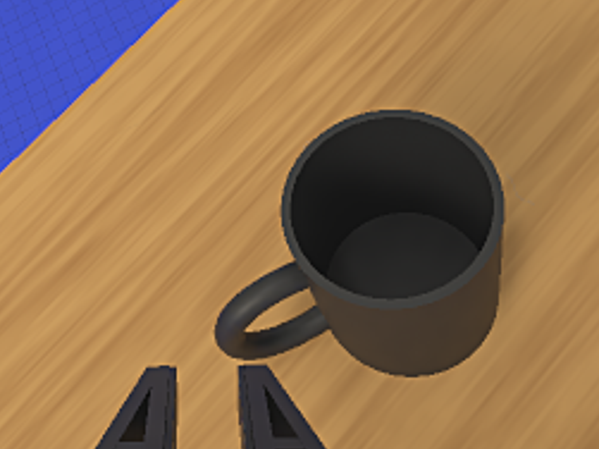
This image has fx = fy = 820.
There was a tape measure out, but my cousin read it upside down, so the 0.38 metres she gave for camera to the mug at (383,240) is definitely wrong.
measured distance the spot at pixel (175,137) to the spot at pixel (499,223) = 0.176 metres
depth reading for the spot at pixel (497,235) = 0.248 metres
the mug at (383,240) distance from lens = 0.335 metres
